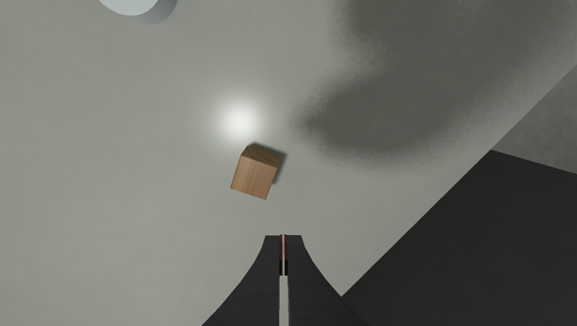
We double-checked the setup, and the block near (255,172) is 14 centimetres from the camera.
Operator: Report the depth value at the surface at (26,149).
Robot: 15.9 centimetres
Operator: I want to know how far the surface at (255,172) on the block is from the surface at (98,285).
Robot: 19.4 centimetres
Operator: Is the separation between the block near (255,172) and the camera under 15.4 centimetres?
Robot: yes
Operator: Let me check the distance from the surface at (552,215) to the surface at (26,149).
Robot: 60.6 centimetres
